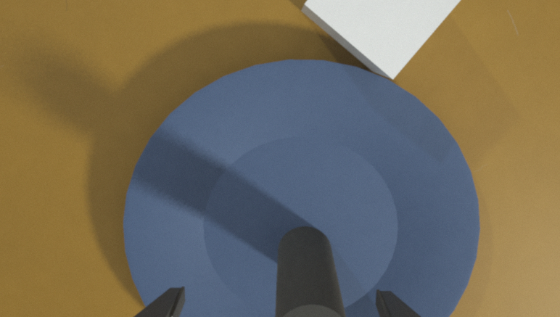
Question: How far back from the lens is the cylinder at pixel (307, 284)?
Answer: 8.7 inches

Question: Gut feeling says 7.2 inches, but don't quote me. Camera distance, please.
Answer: 8.7 inches

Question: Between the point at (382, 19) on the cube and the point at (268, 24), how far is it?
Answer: 3 inches

